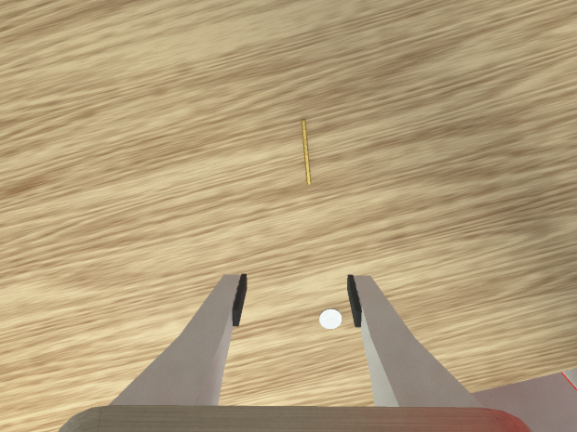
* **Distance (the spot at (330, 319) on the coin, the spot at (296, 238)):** 9cm
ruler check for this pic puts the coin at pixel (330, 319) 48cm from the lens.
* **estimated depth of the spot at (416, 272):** 47cm
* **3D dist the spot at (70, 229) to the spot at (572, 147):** 46cm
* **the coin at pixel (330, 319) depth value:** 48cm
